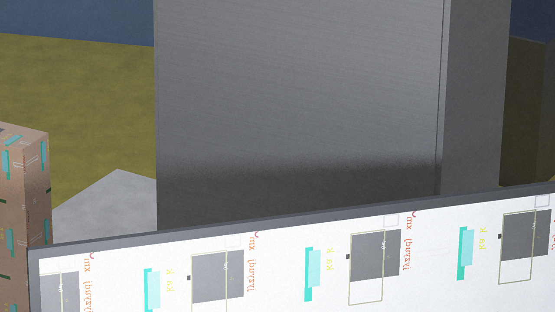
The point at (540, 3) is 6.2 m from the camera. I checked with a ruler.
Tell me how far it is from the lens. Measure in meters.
6.2

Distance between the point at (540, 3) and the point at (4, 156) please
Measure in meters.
3.72

